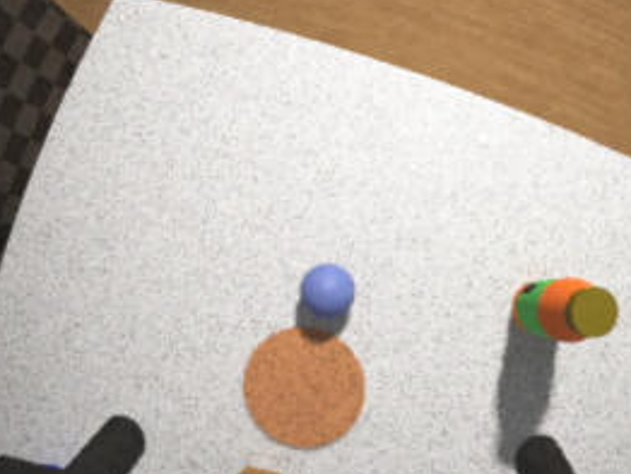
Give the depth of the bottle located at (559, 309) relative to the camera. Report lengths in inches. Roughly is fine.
12 inches.

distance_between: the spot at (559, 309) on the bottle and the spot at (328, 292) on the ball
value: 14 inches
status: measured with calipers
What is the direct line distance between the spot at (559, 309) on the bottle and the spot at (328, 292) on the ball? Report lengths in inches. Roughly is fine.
14 inches.

